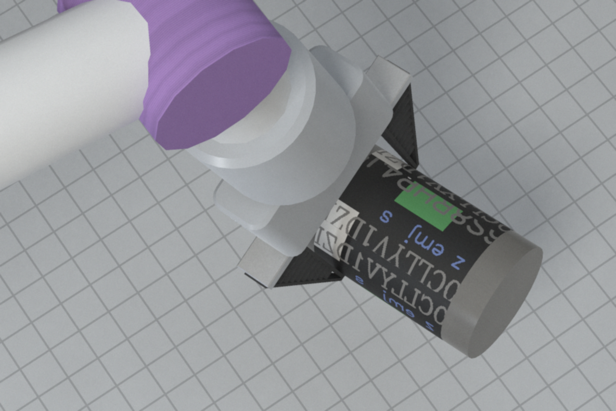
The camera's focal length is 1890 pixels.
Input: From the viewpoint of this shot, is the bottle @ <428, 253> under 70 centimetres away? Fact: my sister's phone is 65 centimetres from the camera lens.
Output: no
